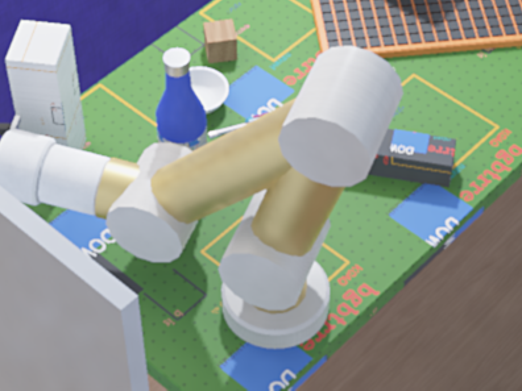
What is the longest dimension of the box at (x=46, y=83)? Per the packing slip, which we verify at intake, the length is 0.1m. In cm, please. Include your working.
Real span = 10.0 cm (your figure)
There's nothing to calculate: the length is 10.0 cm.
